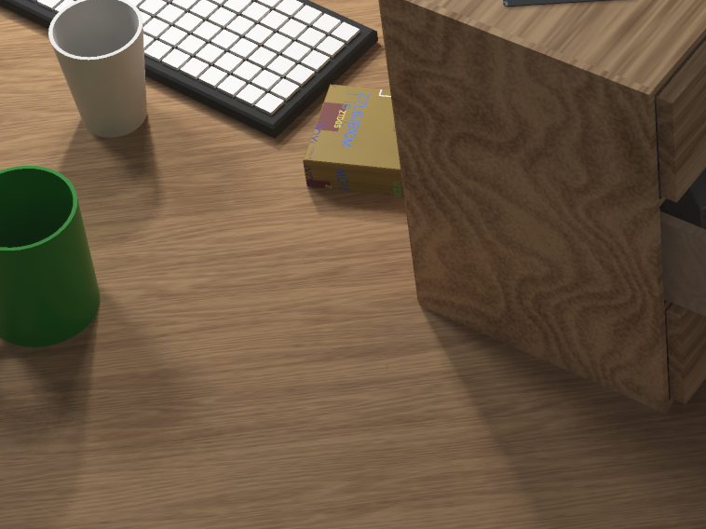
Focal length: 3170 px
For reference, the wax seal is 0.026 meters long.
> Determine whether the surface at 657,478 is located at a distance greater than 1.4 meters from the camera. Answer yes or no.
yes
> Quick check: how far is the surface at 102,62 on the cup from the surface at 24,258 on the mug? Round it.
0.2 meters
